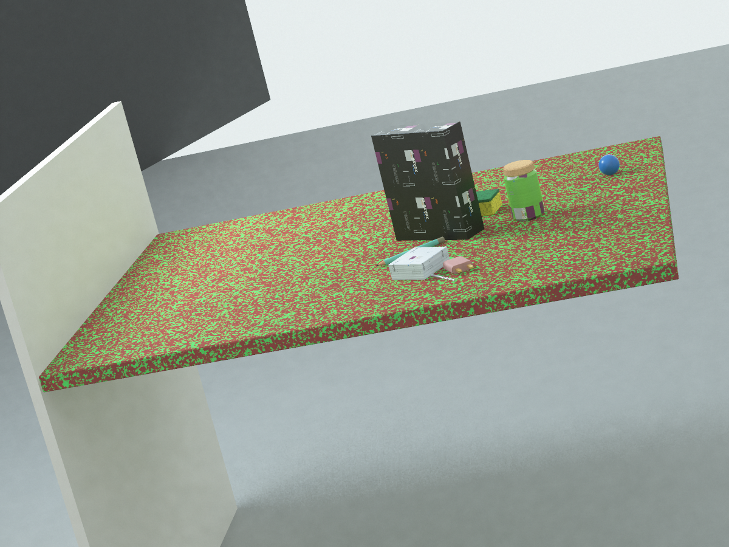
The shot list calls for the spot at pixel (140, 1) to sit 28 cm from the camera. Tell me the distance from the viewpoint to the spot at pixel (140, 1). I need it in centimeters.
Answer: Depth: 777 cm.
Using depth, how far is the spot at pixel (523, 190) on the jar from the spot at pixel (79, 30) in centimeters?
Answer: Close to 470 cm.
